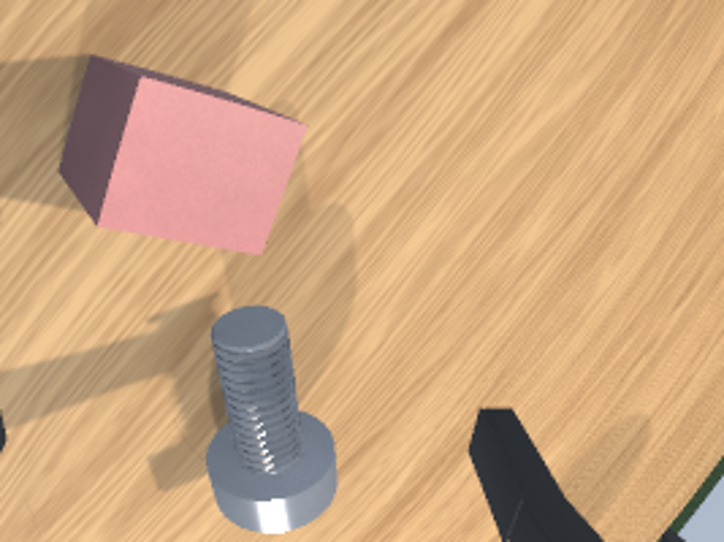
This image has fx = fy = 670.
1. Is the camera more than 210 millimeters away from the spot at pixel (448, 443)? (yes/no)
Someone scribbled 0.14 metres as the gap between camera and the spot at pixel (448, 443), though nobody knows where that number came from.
yes
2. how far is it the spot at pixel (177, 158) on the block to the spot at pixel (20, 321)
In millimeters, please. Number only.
68
